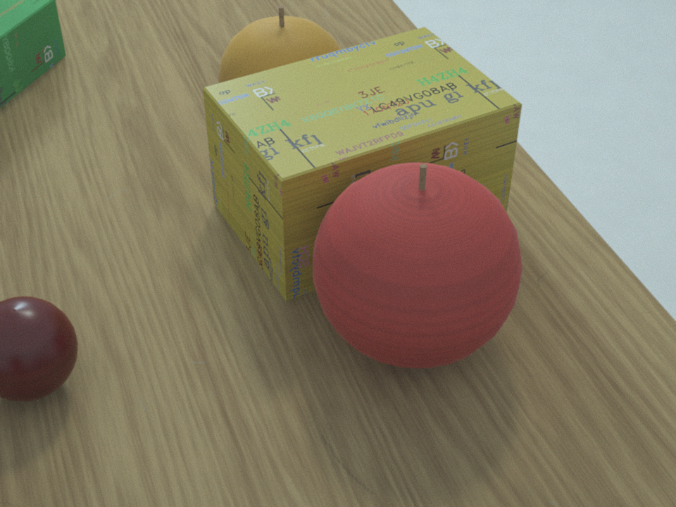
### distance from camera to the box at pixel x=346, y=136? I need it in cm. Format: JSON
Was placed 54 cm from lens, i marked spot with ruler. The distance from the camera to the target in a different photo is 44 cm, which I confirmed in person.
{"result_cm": 54}

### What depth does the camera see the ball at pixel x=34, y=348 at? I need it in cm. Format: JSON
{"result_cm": 48.1}

